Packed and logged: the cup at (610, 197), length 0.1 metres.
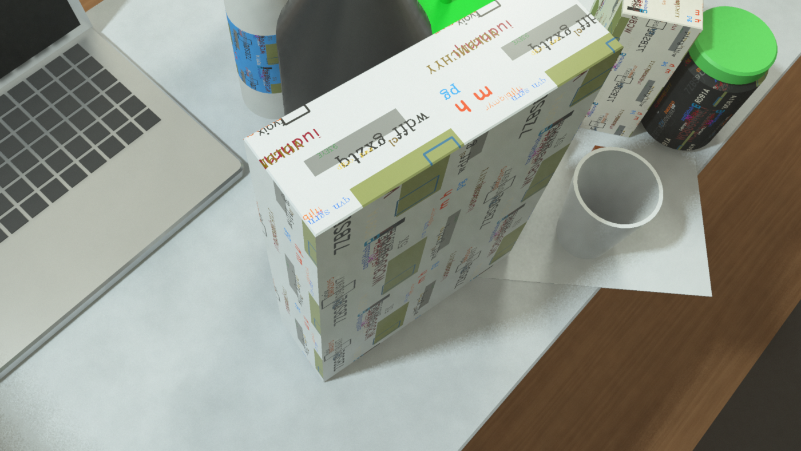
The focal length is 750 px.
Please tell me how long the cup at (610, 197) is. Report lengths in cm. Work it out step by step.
Real size ≈ 10.0 cm (as stated)
No estimate is needed, so the answer is 10.0 cm.
